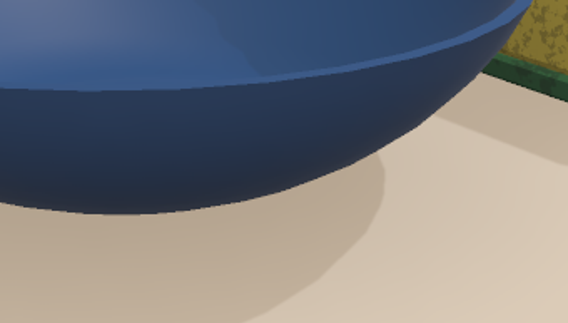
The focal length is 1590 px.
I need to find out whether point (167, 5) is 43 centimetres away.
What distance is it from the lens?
approximately 38.2 centimetres

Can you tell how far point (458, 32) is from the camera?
approximately 33.2 centimetres

